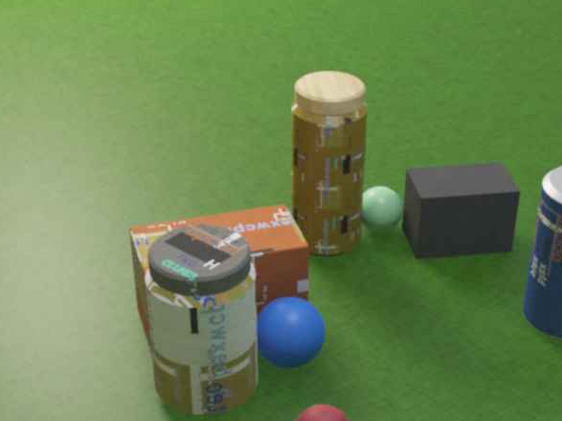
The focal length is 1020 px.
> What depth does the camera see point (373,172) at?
991 millimeters.
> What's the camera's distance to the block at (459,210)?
841 millimeters.
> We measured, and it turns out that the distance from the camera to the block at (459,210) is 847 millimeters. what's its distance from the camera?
847 millimeters.
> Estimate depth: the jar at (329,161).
817 millimeters.
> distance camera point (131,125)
1084 millimeters.
